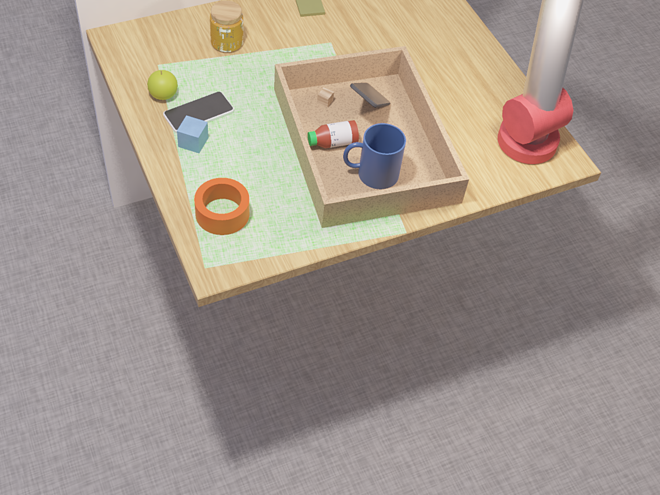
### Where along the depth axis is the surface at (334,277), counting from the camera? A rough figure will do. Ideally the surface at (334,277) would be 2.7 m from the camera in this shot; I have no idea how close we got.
2.5 m.

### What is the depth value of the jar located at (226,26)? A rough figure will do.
2 m.

